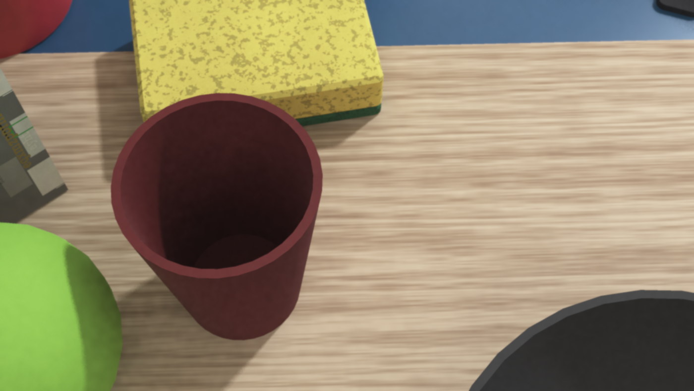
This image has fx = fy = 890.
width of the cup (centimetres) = 6.5
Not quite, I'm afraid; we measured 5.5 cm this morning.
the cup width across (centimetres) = 5.5
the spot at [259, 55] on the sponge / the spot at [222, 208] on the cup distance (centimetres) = 6.1
